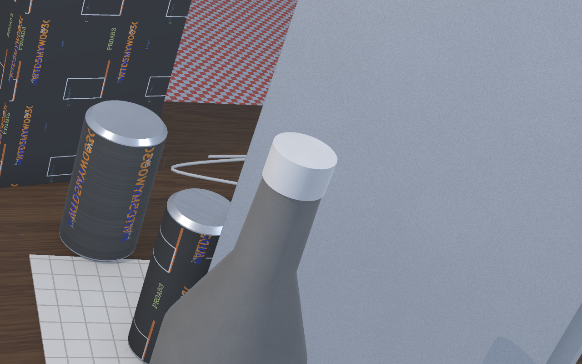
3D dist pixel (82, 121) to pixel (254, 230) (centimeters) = 46
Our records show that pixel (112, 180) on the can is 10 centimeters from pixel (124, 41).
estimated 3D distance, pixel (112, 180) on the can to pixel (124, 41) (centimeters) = 10
